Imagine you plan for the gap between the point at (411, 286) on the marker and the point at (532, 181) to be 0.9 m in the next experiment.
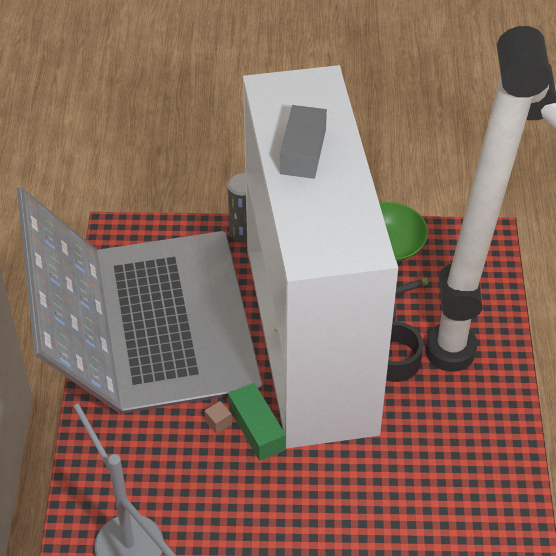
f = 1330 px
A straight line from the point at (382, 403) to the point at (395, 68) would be 1.8 m long.
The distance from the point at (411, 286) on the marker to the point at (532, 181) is 1.1 m.
